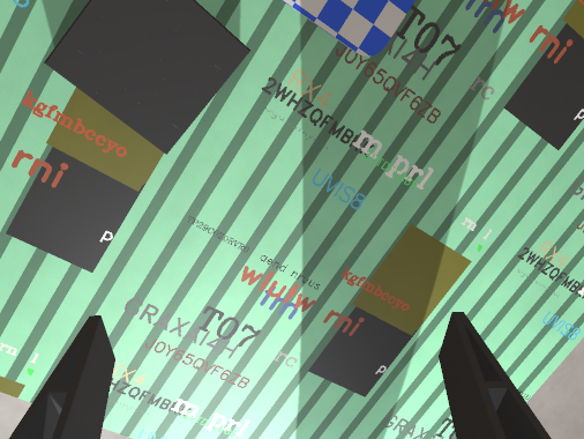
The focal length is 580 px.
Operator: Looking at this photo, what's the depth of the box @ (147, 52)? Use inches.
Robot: Approx. 11.6 inches
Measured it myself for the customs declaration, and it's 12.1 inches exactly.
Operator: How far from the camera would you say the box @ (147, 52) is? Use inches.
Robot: 12.1 inches
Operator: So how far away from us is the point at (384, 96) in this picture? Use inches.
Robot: Approx. 15.4 inches
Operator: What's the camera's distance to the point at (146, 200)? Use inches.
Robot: Approx. 15 inches
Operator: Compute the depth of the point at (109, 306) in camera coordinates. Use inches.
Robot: Approx. 15.9 inches
